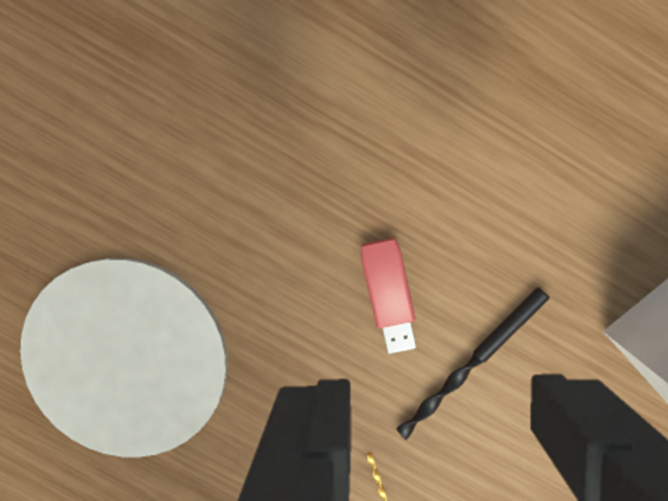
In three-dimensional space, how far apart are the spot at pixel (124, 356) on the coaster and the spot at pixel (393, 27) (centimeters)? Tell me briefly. 17.8cm
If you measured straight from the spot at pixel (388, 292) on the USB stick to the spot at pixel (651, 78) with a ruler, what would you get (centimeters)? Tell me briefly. Just about 13.4cm.
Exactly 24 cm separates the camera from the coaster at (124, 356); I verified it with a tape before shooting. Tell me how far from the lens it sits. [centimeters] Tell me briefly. That's 24cm.
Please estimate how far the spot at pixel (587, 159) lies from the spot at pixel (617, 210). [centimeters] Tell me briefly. 2.4cm
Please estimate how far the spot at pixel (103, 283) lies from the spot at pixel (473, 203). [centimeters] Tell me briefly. It comes to 15.9cm.
